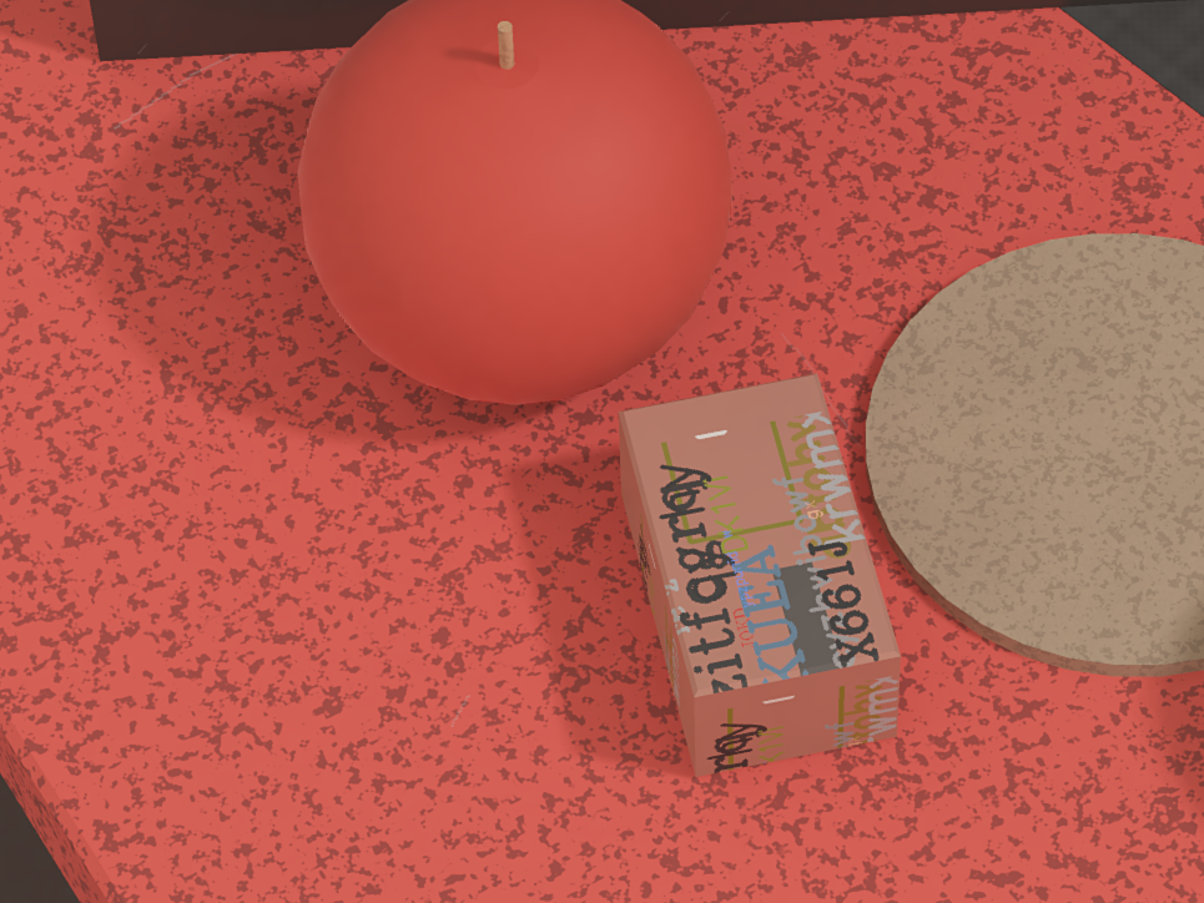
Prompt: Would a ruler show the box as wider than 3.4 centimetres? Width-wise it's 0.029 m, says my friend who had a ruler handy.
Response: No

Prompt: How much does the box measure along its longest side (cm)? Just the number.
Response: 4.9

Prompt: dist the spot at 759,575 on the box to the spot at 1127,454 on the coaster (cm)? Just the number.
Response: 6.1

